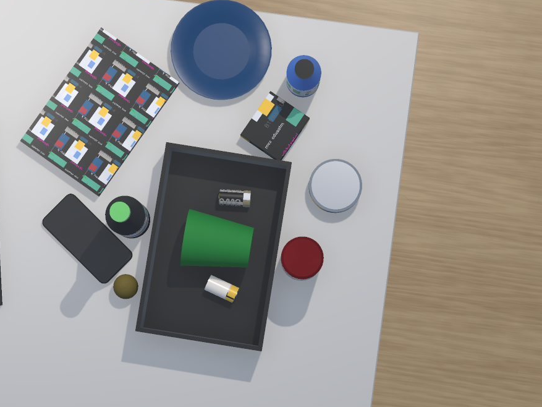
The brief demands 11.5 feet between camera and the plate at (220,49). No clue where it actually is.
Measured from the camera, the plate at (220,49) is 9.7 feet away.
